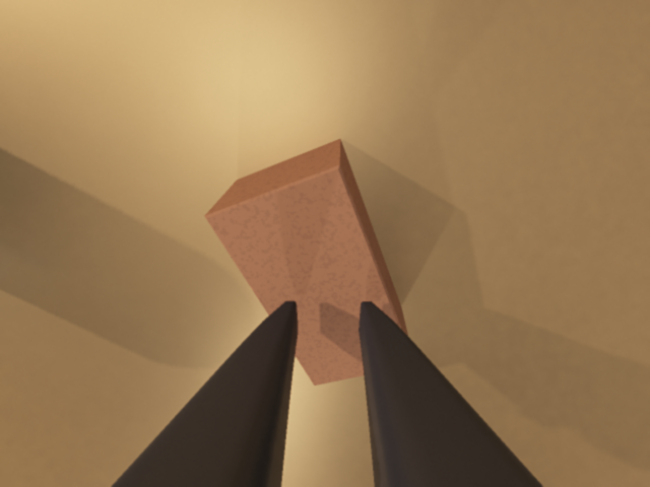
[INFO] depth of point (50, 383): 224 mm
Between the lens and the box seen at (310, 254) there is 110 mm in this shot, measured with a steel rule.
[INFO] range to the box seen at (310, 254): 110 mm
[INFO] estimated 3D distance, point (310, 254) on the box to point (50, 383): 246 mm
